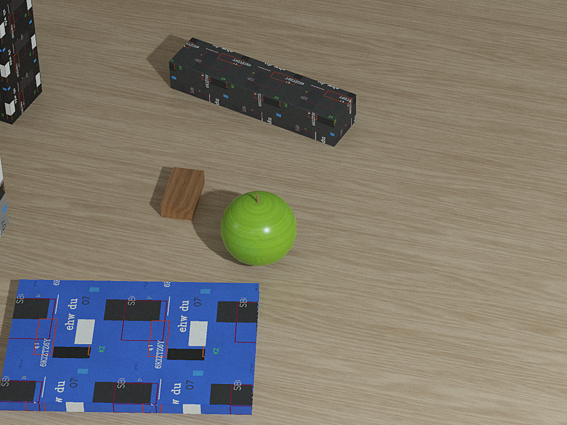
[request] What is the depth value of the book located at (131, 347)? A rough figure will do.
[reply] 1.9m or so.
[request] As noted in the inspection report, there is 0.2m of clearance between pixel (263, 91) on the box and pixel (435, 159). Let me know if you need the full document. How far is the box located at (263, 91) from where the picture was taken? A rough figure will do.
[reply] 2.3m.
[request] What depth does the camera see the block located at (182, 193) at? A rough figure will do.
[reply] Depth: 2.2m.
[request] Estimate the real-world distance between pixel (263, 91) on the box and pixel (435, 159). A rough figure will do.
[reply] The stated value is 0.2m.
